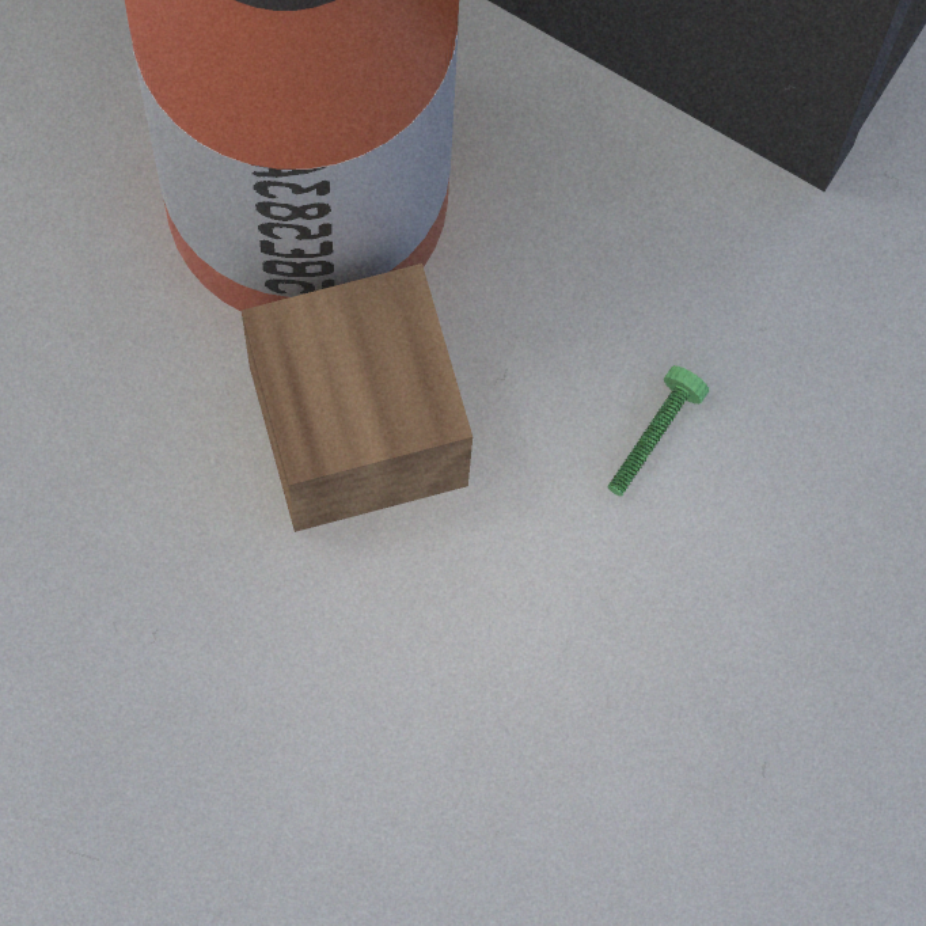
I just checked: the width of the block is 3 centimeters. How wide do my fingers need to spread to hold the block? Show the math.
Physical size ≈ 3.0 cm (as stated)
Answer: 3.0 cm
